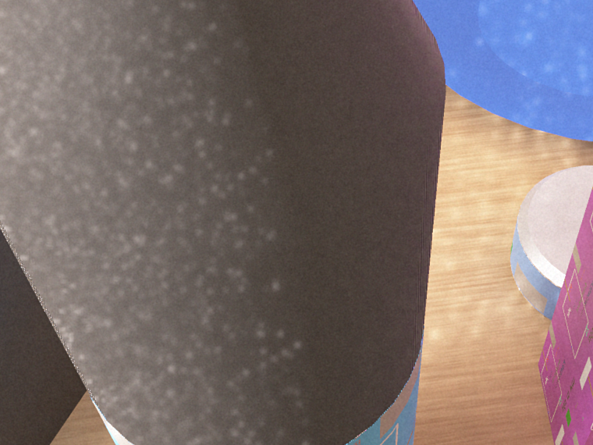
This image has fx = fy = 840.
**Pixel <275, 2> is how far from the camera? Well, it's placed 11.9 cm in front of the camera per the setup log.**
11.9 cm

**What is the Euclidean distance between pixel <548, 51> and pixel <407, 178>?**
40.9 cm

